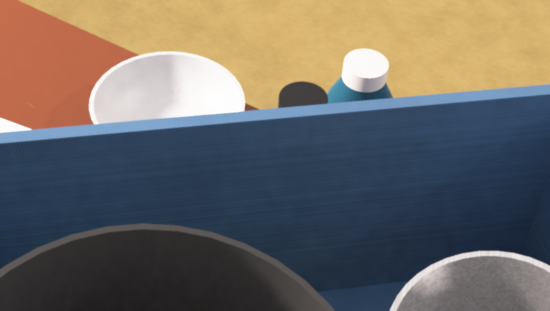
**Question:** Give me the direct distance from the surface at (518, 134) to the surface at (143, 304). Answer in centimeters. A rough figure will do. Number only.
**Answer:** 25

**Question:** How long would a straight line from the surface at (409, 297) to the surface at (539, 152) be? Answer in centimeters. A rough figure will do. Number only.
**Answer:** 18

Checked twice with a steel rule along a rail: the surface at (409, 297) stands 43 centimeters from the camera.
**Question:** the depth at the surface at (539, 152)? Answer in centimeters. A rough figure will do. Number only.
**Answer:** 57

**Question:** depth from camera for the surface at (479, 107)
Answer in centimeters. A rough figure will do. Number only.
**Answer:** 53

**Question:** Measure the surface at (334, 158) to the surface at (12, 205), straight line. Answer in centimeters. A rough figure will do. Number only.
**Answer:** 18

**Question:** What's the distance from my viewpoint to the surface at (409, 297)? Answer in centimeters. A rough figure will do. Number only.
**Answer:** 43

